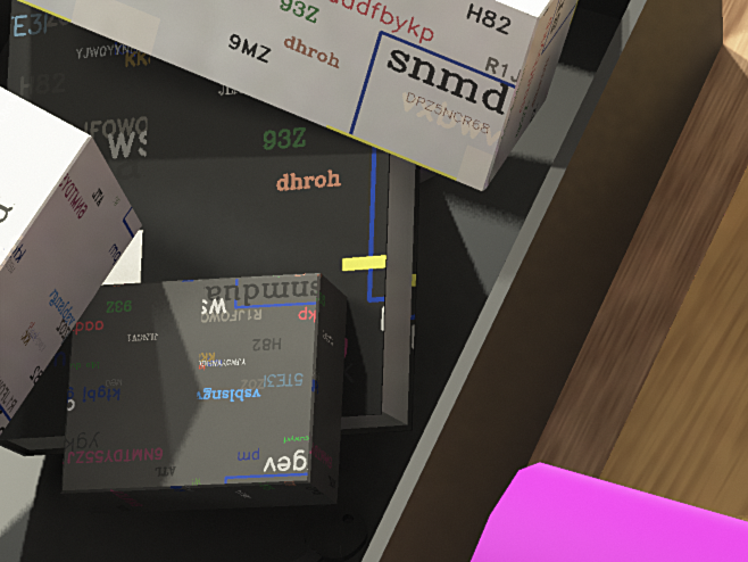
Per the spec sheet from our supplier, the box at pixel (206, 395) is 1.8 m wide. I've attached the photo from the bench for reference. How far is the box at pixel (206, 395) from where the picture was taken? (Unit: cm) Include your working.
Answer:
1.8 m can't be right, so I'll go by the picture.
True size ~ 9.3 cm
Opposite edges: (67, 399), (342, 388)
Apparent size = sqrt((342 - 67)**2 + (399 - 388)**2) = 275 px
Focal length ~ 4430 px
Distance = focal length * true size / apparent size = 4430 * 9.3 / 275 = 149.8 cm
